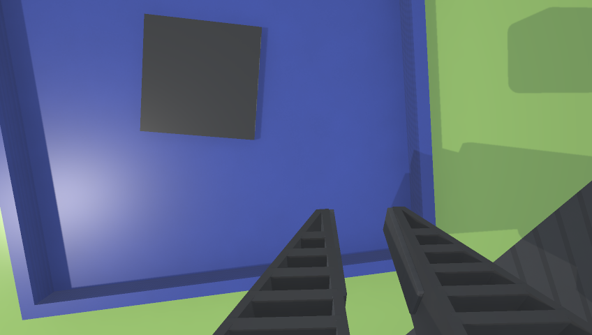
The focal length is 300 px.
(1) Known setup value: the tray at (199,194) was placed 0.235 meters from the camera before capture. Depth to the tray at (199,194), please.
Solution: 0.235 meters
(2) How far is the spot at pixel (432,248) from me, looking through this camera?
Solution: 0.105 meters
